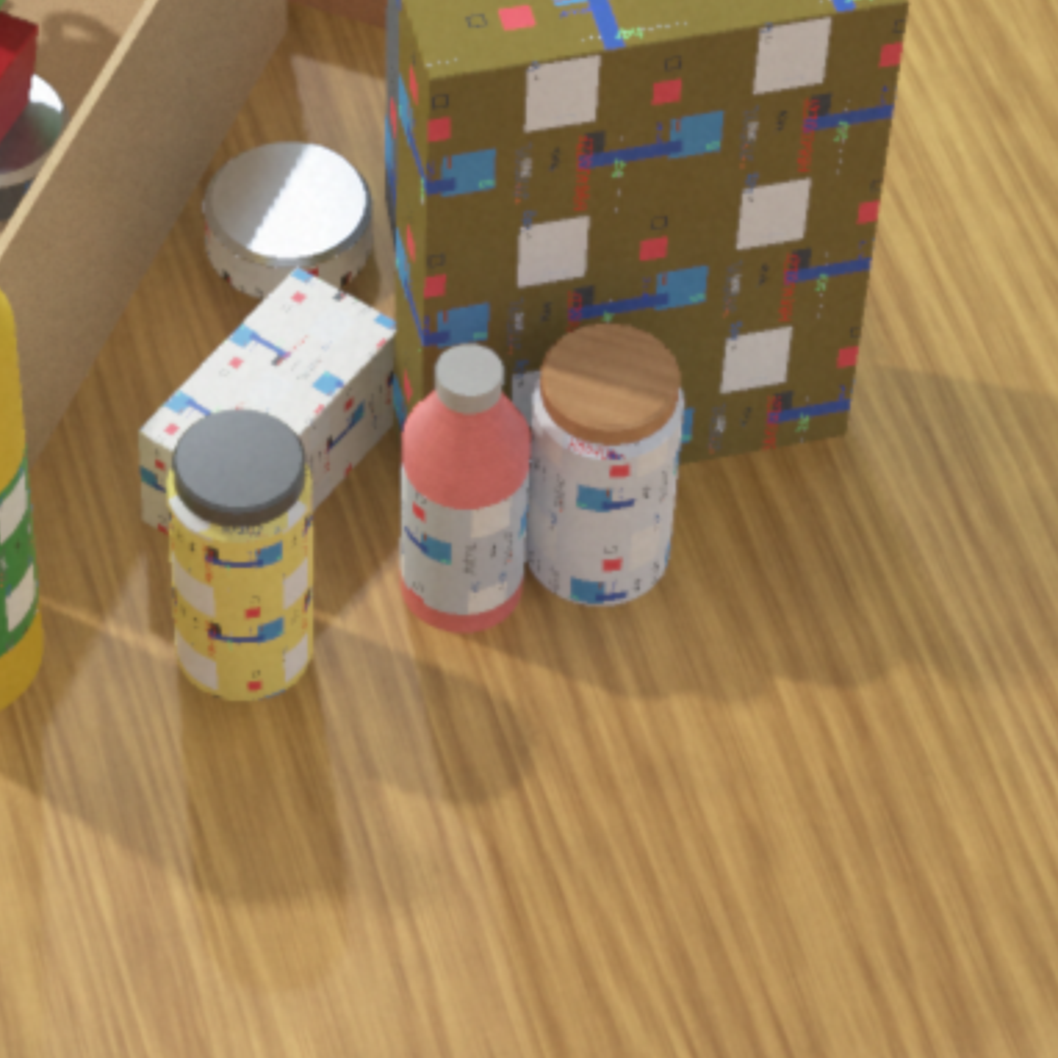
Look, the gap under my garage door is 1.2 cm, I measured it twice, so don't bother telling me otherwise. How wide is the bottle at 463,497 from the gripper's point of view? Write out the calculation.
Distance from the camera ≈ 199.7 cm
Opposite edges: (402, 488), (527, 488)
Apparent size = 527 − 402 = 125 px
Focal length ≈ 4340 px
Physical size = distance from the camera × apparent size ÷ focal length = 199.7 × 125 ÷ 4340 = 5.8 cm
